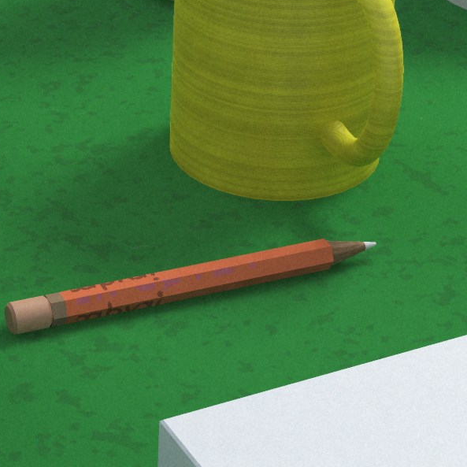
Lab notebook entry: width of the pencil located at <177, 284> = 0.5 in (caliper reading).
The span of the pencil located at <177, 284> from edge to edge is 0.5 in.
